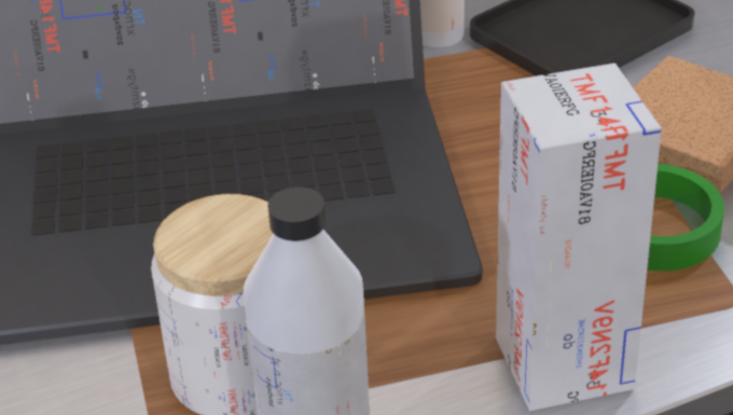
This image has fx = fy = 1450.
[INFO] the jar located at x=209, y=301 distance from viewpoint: 84.2 centimetres.
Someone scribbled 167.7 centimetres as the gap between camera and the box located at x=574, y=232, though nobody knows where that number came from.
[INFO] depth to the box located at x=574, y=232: 81.9 centimetres.
